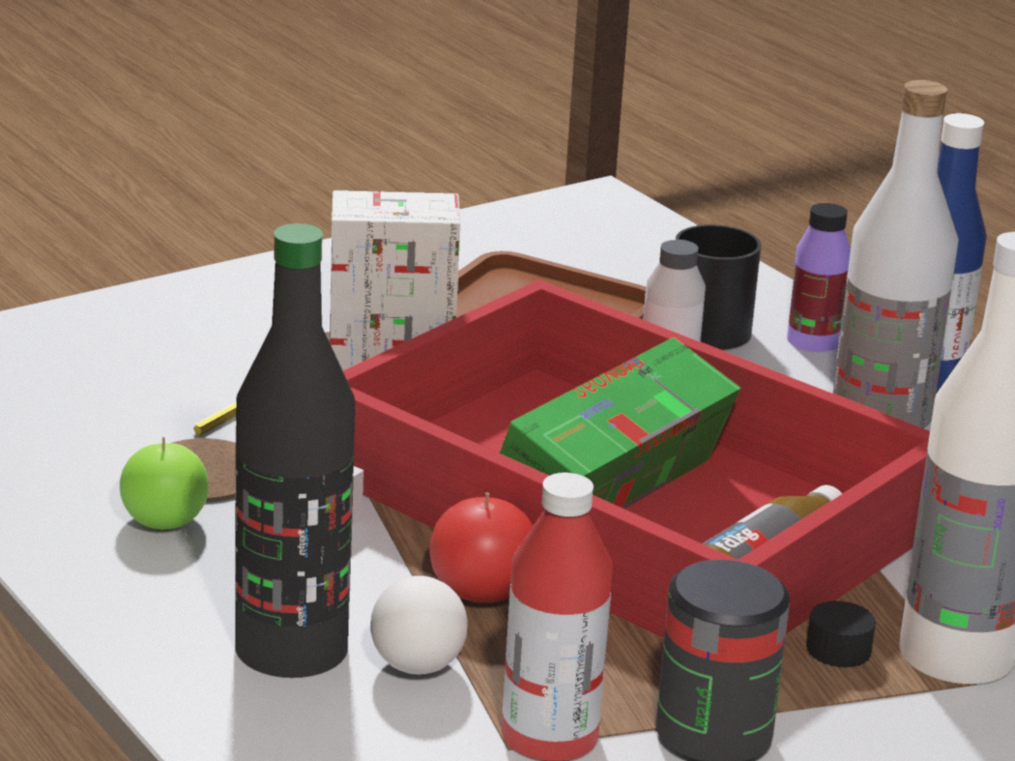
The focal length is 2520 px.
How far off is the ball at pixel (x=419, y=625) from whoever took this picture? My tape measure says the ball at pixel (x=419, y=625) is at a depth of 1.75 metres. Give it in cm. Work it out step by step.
Depth = 175.0 cm, as given
So the depth is 175.0 cm.
